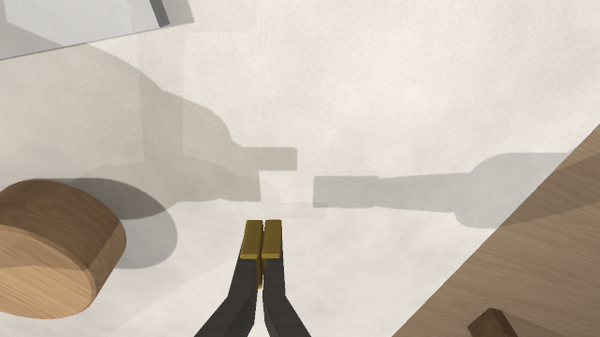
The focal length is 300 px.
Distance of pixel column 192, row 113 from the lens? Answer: Roughly 0.114 m from the viewpoint.
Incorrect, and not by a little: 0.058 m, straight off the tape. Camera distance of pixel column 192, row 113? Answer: The camera is 0.058 m from pixel column 192, row 113.
